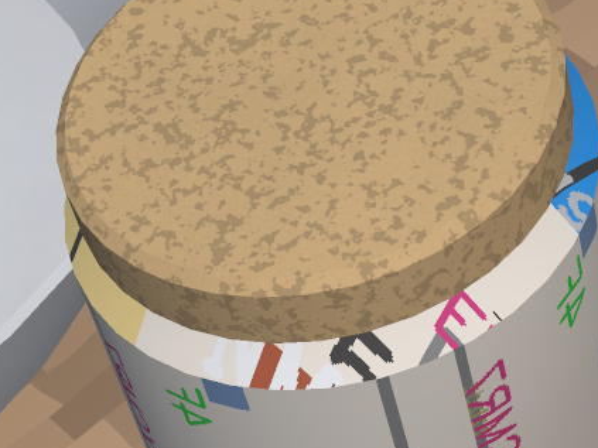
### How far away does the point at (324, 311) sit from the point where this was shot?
Approximately 36.9 cm.

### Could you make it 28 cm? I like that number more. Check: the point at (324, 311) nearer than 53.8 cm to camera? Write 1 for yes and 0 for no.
1

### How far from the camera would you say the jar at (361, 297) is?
It's about 36.7 cm away.

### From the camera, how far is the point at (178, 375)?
38.6 cm, roughly.

